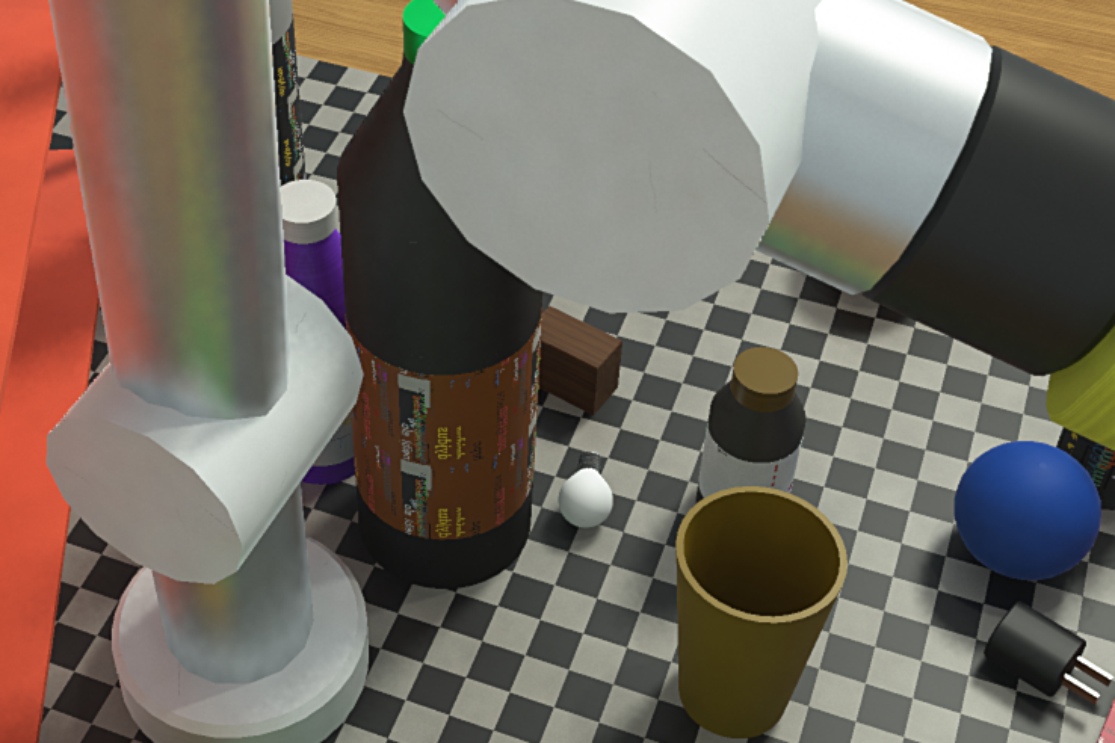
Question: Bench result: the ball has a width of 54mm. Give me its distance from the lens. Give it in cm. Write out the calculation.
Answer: Actual size ≈ 5.4 cm (from the question)
Endpoints: (954, 510), (1100, 510)
Size in the image = 1100 − 954 = 146 px
Focal length ≈ 1730 px
Distance = focal length × actual size ÷ size in the image = 1730 × 5.4 ÷ 146 = 64.0 cm
